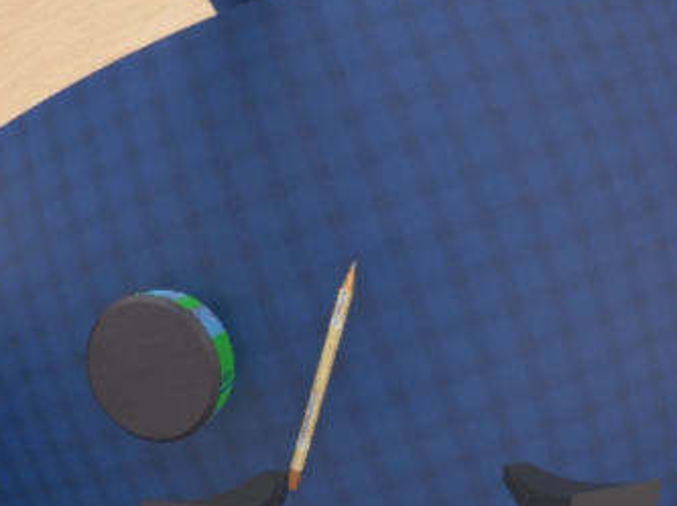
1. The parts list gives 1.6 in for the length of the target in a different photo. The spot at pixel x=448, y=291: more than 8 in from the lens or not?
yes
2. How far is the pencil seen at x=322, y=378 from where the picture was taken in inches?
10.7 in
